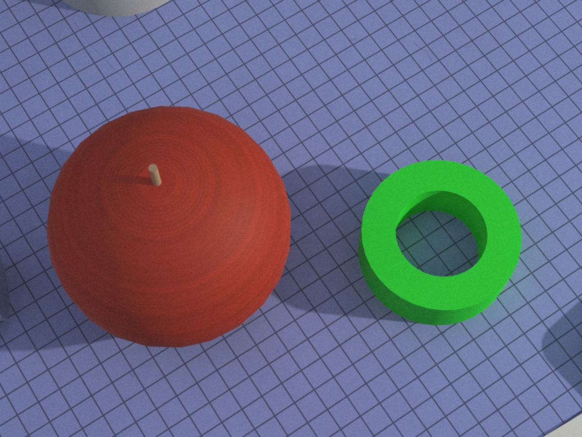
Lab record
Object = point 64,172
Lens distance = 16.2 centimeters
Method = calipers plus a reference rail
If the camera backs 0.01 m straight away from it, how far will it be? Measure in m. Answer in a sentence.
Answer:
That comes to 0.172 m.
